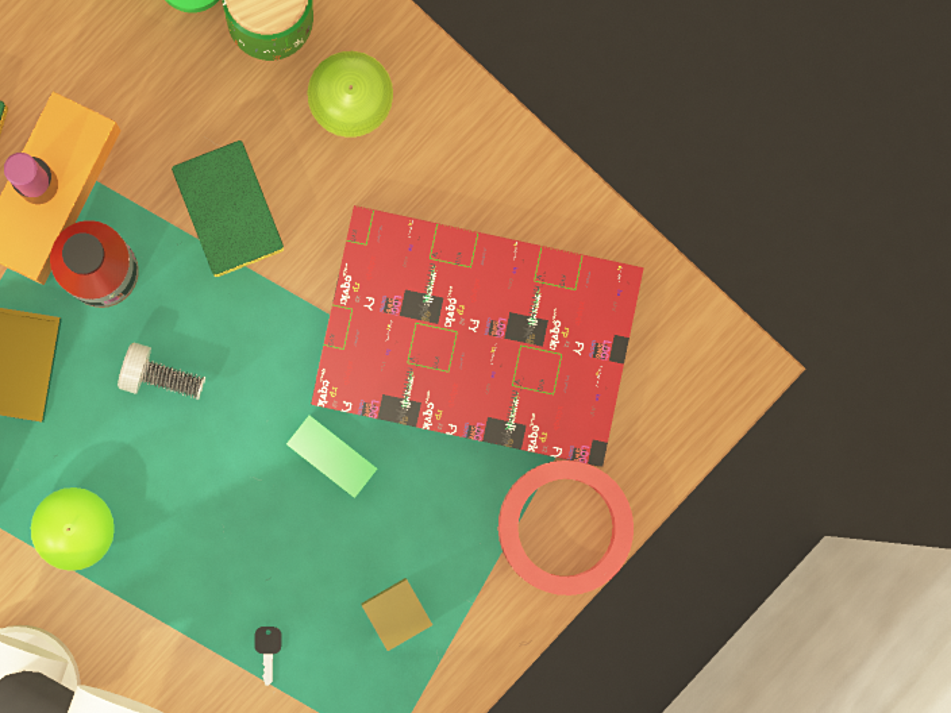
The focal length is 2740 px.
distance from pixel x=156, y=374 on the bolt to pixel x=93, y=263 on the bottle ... 0.16 metres
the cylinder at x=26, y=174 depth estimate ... 1.97 metres
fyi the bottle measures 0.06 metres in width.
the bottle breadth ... 0.06 metres
